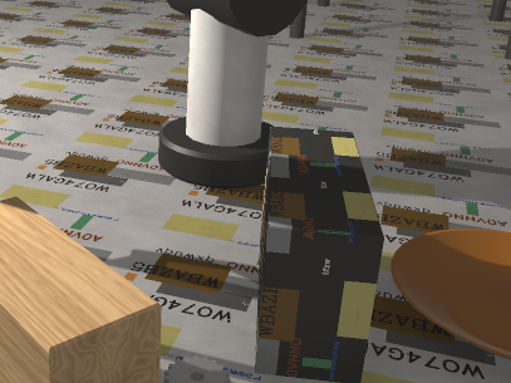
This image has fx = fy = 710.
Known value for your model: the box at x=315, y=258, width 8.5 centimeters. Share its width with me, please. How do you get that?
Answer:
Actual span = 8.5 cm (given)
There's nothing to calculate: the width is 8.5 cm.
